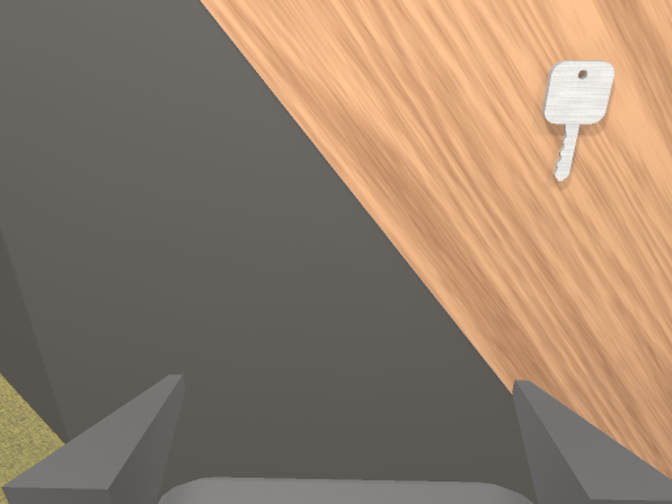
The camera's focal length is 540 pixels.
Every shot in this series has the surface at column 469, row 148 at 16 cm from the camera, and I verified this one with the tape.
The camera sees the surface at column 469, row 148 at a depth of 16 cm.
